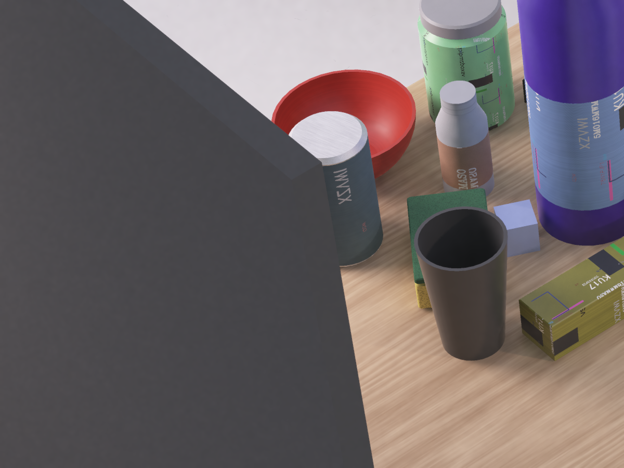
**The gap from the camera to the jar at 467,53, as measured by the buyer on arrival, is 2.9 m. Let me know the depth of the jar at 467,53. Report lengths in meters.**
2.9 m.

